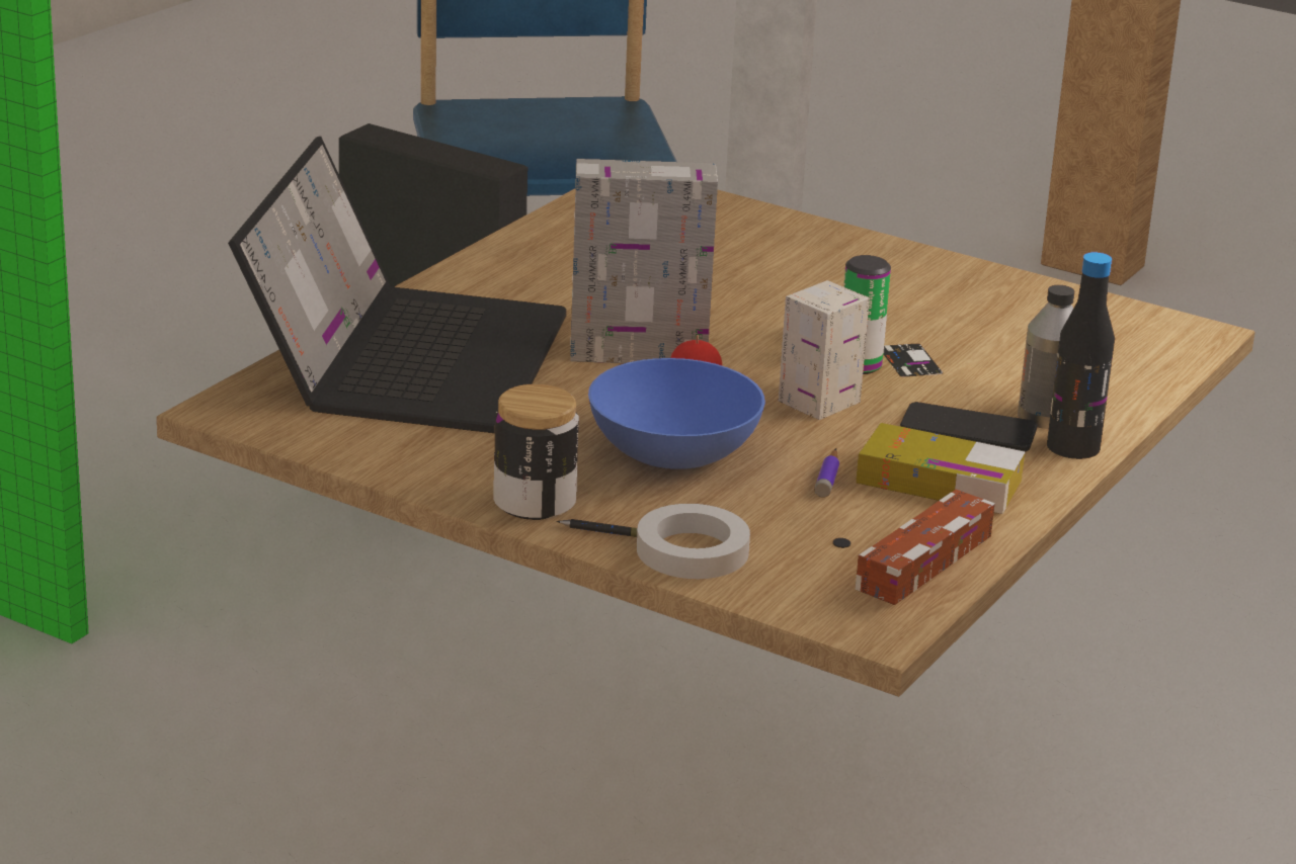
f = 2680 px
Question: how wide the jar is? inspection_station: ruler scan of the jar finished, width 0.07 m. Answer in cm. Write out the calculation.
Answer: True size = 7.0 cm (from the question)
Answer: 7.0 cm
